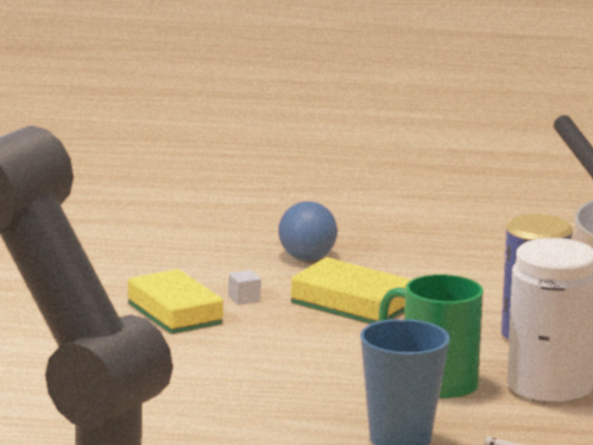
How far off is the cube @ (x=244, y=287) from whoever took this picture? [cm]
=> 375
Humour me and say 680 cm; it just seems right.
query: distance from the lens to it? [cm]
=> 375
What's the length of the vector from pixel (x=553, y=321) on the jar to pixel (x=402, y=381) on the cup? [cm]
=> 19
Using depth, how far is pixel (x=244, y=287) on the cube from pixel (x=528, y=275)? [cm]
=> 37
